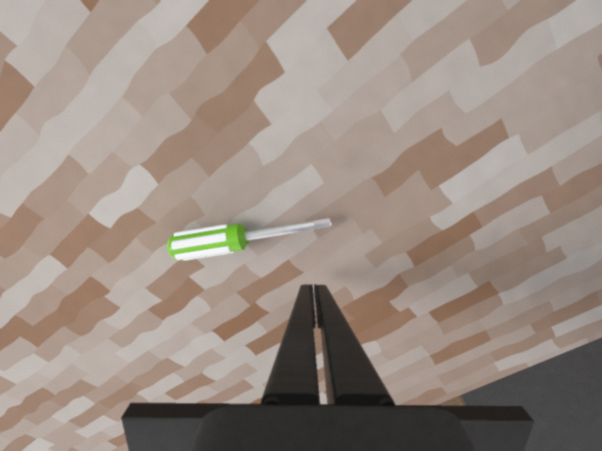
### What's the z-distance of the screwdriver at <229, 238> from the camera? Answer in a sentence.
It's about 17 cm away.

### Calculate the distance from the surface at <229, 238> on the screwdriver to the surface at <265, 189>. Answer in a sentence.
I get 4 cm.

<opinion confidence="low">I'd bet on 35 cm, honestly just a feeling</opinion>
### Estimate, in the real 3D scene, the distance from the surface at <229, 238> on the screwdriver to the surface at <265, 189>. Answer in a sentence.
It's about 4 cm.

